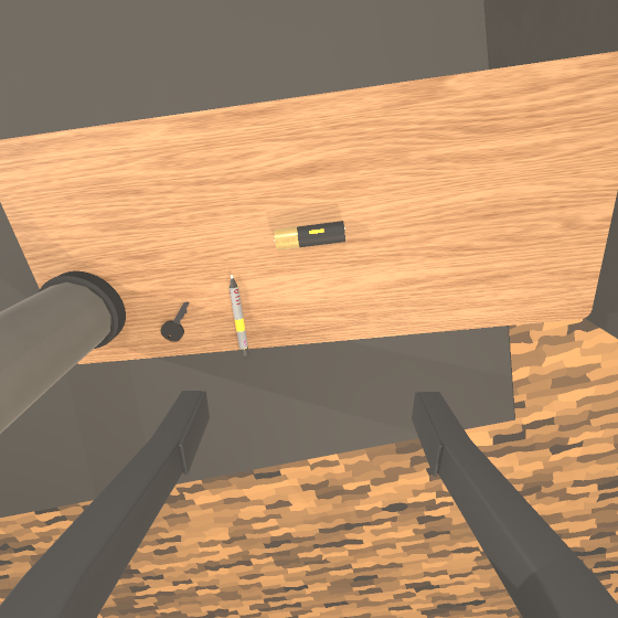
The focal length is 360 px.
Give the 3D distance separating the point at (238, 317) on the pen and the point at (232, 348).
about 1.9 inches

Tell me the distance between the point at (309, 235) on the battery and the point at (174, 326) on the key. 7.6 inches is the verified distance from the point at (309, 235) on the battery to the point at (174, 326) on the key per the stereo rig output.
7.6 inches

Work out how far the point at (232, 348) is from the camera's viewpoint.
about 16.9 inches

